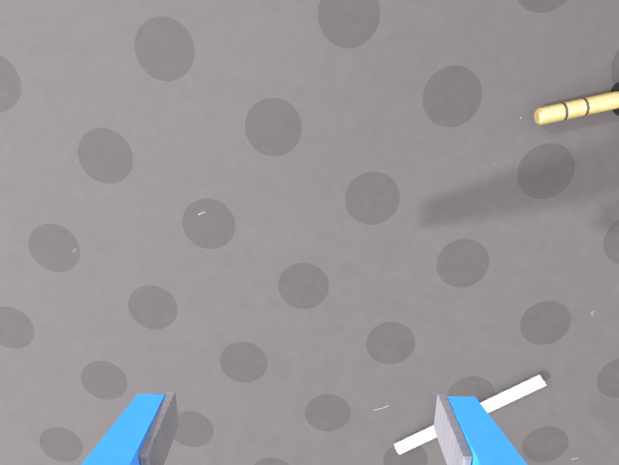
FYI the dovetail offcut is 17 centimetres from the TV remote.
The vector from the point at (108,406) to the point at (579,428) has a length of 23.5 centimetres.
